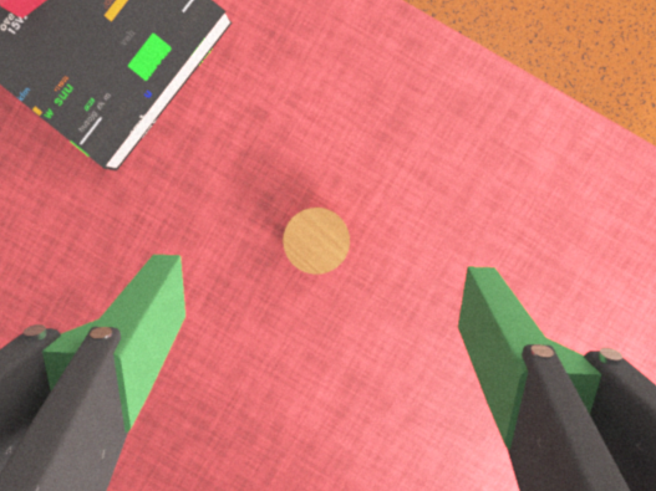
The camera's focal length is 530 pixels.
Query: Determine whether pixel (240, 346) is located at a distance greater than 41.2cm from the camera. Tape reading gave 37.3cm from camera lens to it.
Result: No
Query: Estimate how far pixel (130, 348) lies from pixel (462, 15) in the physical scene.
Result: 112.1cm
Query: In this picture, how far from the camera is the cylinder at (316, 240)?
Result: 33.3cm
